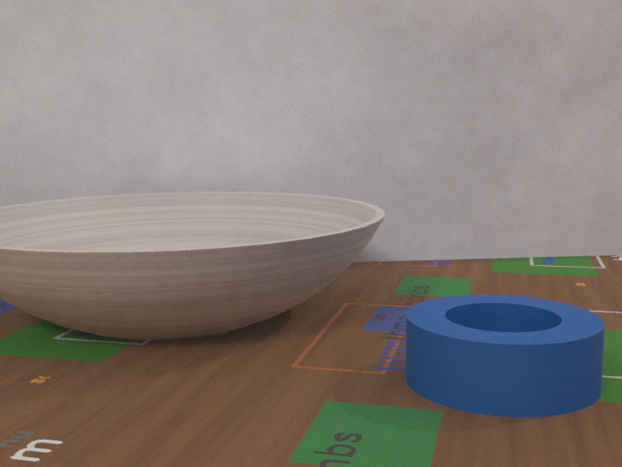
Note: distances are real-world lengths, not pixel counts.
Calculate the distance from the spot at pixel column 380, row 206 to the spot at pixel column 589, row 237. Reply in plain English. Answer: I'd say 11.2cm.
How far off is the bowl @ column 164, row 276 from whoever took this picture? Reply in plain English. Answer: Depth: 22.6cm.
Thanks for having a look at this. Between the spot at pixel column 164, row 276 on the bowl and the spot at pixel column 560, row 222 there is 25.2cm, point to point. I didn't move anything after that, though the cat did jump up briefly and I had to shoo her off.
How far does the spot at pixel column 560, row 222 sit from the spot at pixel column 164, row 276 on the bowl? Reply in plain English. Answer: It comes to 25.2cm.
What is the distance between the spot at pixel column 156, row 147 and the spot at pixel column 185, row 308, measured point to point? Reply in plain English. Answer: 16.6cm
